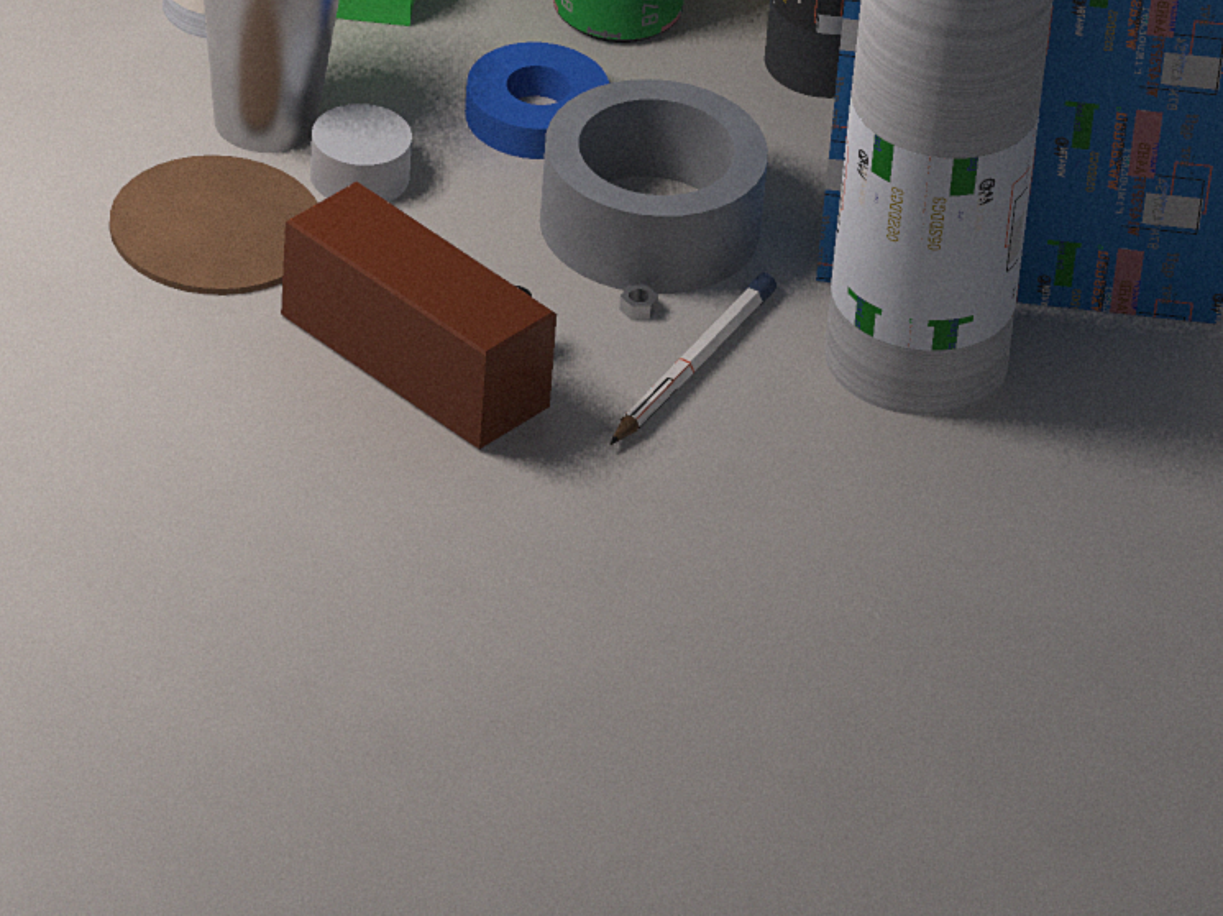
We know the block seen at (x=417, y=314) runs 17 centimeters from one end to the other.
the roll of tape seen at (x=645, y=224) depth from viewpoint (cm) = 427
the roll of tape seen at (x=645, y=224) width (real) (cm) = 12
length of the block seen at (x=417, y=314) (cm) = 17
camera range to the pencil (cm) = 424
